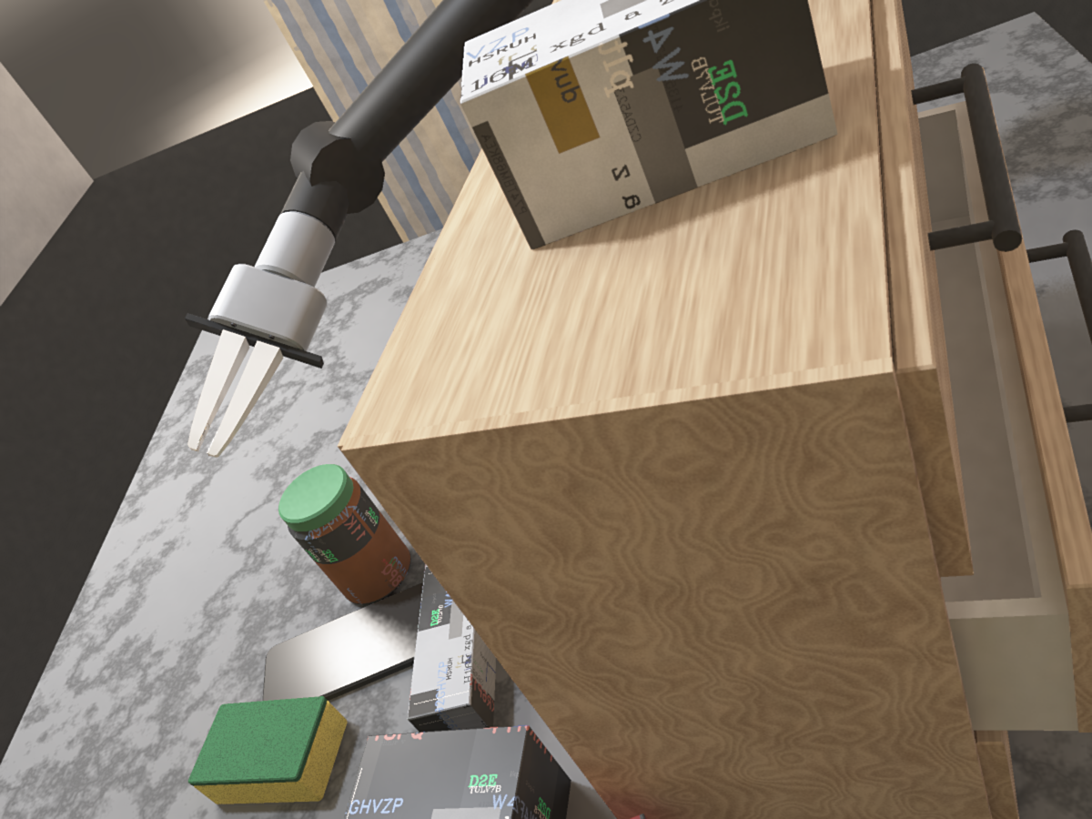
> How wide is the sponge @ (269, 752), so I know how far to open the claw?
72 mm
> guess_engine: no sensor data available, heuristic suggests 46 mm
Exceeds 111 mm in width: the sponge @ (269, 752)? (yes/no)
No
